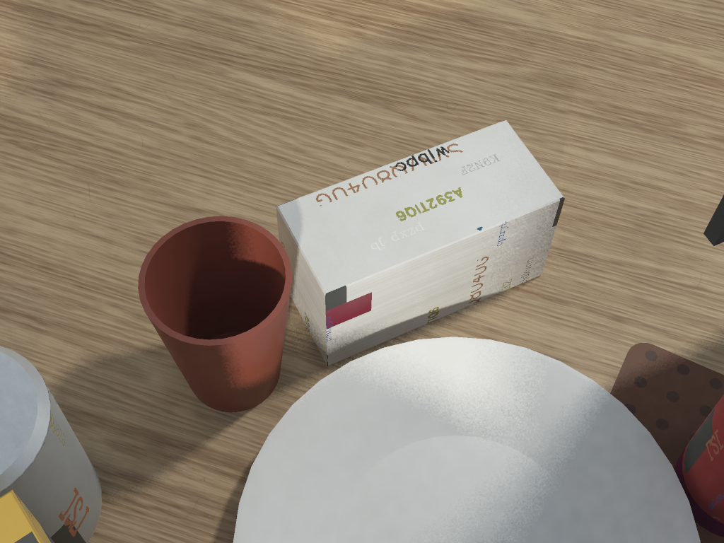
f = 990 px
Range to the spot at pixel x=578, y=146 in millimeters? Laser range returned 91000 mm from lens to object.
91000 mm can't be right. It looks like about 622 mm.
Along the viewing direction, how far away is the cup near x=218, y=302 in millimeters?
520 mm
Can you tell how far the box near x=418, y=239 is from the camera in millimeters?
491 mm
